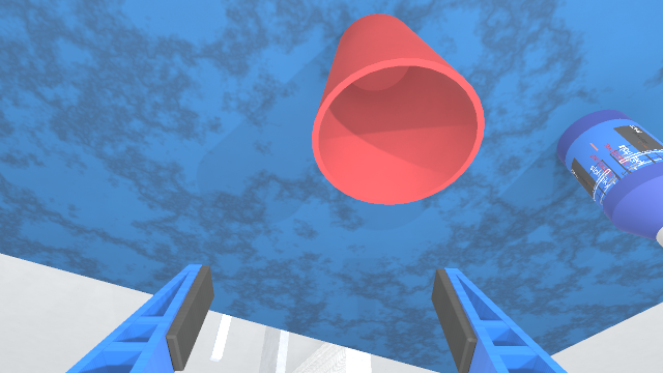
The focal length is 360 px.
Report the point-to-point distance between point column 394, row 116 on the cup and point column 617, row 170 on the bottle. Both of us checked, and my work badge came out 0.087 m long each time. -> 0.156 m.
